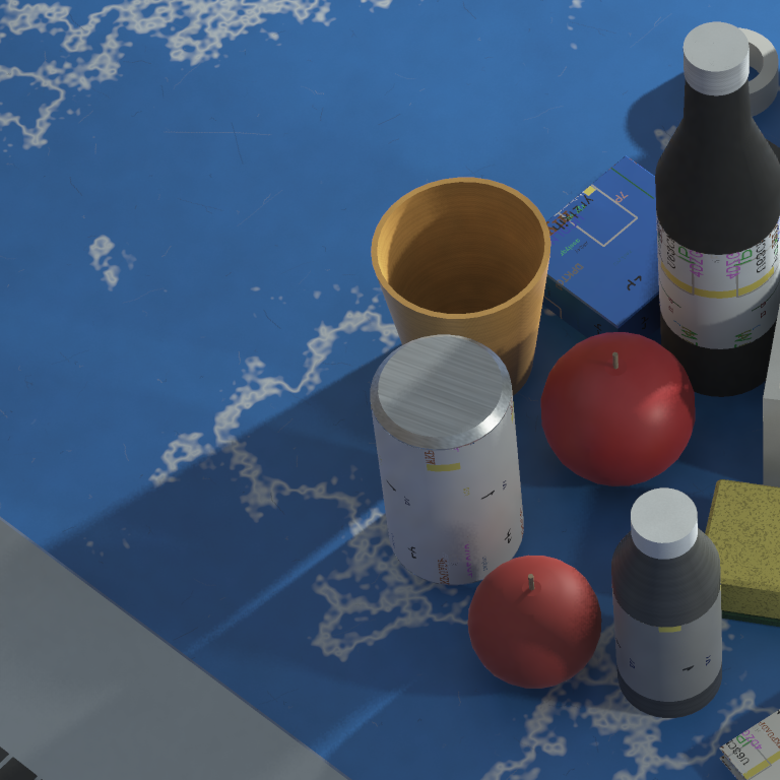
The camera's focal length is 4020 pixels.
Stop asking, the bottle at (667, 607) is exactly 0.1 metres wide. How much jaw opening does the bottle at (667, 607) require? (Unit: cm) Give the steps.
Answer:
Real size = 10.0 cm (from the question)
No estimate is needed, so the answer is 10.0 cm.
